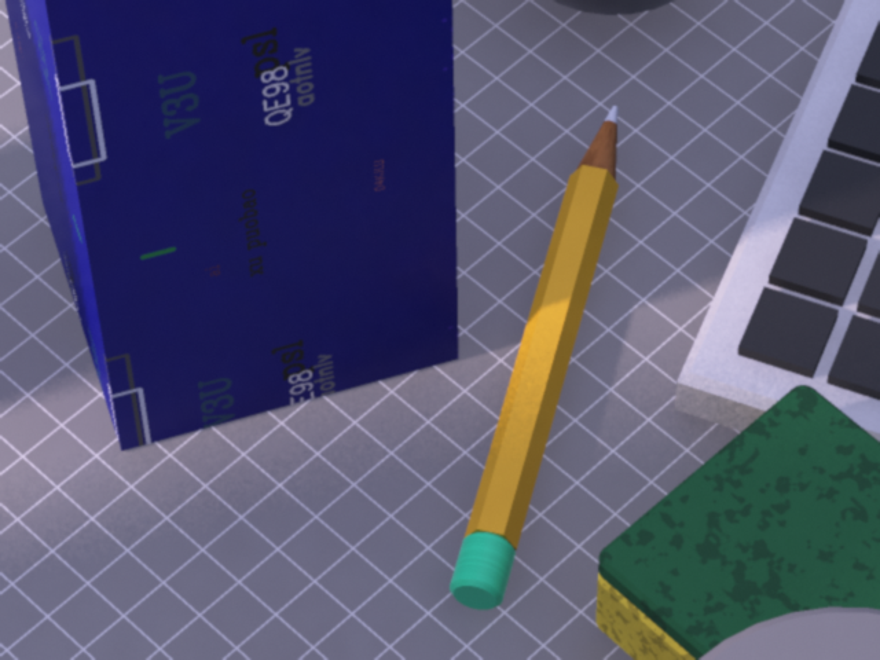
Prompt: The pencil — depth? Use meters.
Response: roughly 0.684 metres

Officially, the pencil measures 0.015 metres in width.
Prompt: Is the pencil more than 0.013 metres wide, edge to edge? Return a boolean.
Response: true

